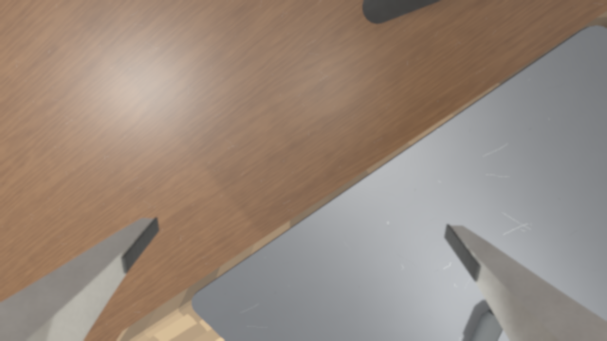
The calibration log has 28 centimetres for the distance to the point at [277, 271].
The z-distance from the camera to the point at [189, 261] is 147 centimetres.
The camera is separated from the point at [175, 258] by 147 centimetres.
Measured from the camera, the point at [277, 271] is 28 centimetres away.
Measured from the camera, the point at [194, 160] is 133 centimetres away.
